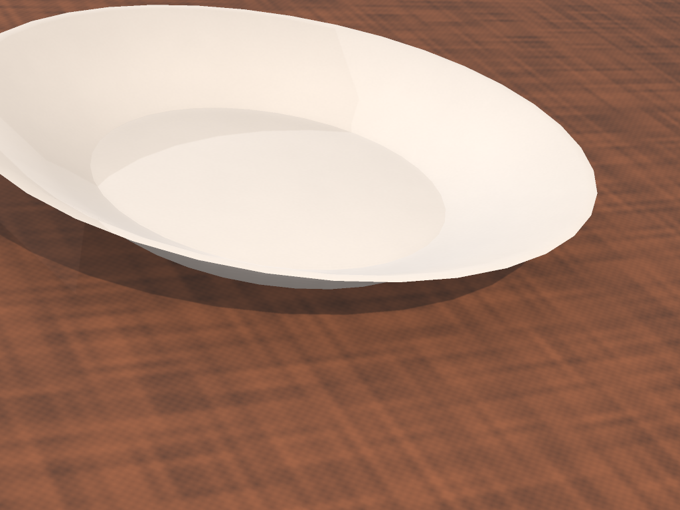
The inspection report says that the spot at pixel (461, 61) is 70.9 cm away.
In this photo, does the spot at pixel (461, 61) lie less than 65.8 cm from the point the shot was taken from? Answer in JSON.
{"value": false}

